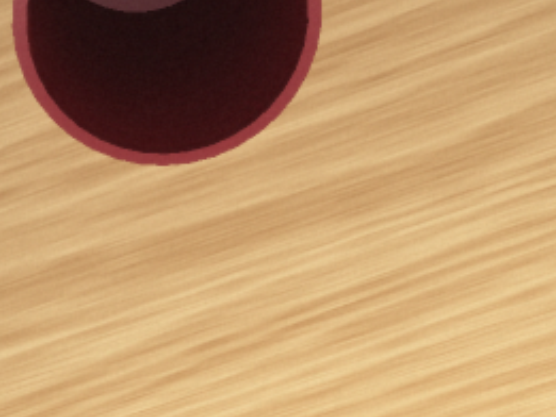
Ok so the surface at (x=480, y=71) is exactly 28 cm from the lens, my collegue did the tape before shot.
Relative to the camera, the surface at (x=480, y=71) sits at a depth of 28 cm.
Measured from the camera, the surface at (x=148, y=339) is 30 cm away.
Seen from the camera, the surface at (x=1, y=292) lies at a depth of 29 cm.
